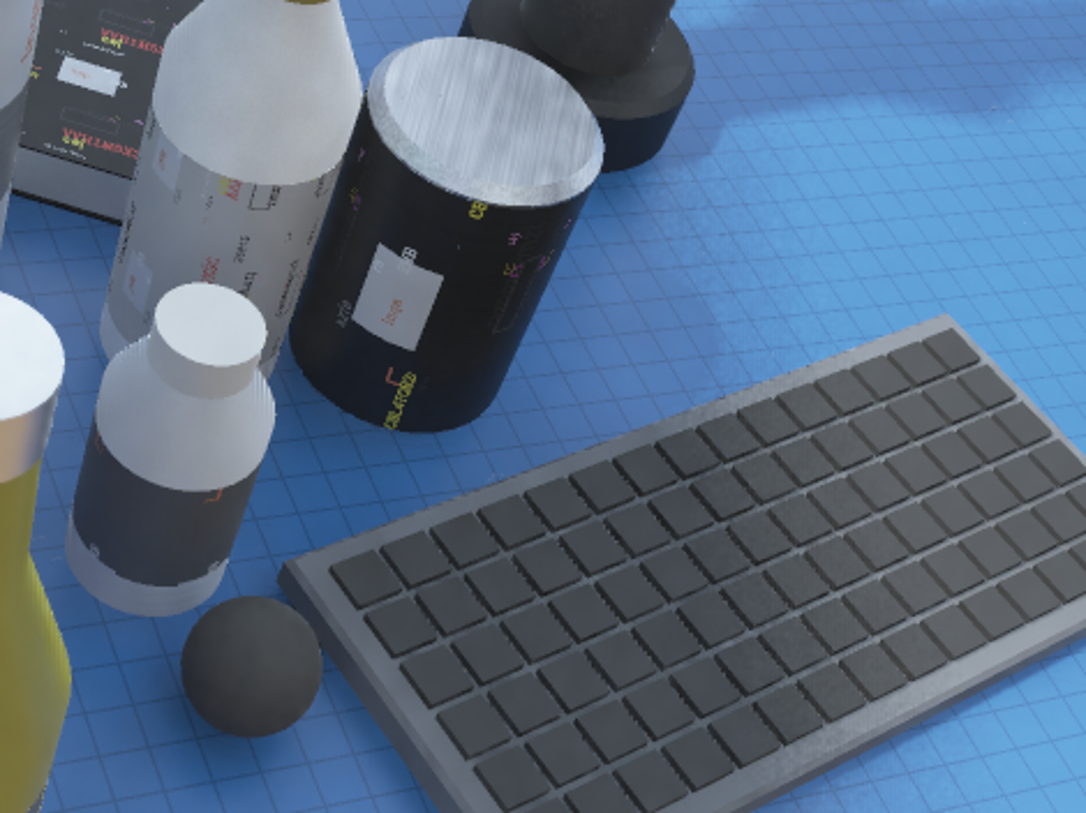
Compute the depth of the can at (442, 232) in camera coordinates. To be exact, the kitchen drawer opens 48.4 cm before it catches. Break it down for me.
Actual size ≈ 12.6 cm
Endpoints: (382, 429), (510, 48)
Size in the image = sqrt((510 - 382)^2 + (429 - 48)^2) = 402 px
Focal length ≈ 2050 px
Depth = focal length * actual size / size in the image = 2050 * 12.6 / 402 = 64.3 cm
